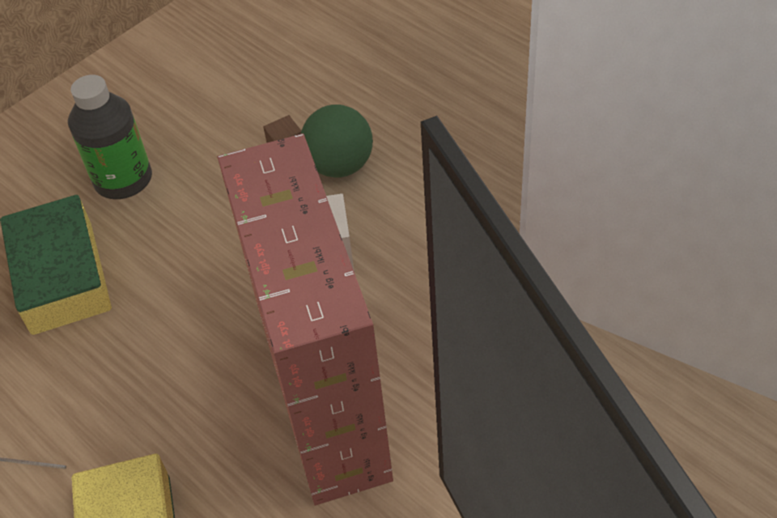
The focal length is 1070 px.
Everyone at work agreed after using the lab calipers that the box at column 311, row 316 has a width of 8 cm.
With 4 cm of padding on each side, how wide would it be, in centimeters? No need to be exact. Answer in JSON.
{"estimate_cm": 16}

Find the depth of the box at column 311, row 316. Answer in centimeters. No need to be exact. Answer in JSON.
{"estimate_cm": 83}

